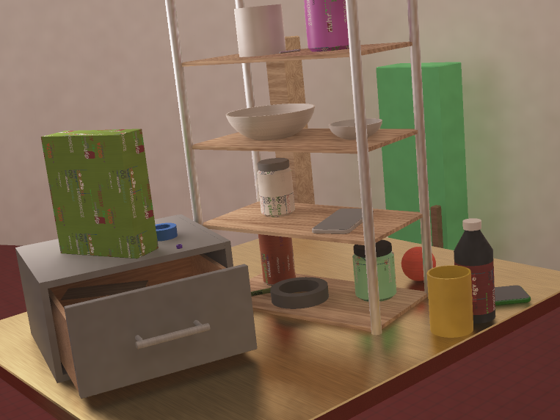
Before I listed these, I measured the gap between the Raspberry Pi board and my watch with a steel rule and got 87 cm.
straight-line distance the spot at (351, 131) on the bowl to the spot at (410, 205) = 206 cm
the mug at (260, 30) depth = 142 cm
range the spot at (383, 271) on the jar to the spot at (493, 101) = 228 cm
